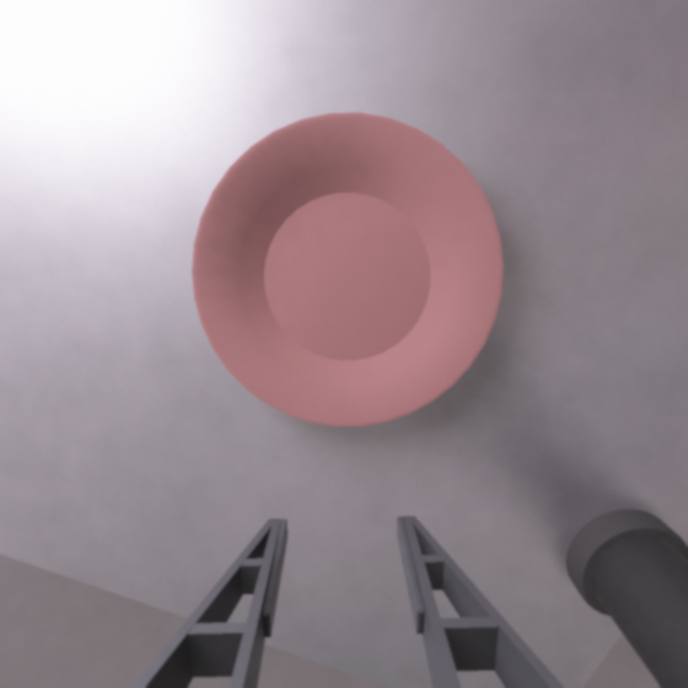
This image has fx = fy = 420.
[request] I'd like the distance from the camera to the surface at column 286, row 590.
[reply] 0.359 m
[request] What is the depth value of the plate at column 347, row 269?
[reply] 0.292 m
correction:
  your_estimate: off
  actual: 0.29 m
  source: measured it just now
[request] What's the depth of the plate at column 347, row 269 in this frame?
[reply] 0.29 m
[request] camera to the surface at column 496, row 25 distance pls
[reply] 0.26 m
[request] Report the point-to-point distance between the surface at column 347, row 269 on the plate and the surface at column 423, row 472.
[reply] 0.168 m
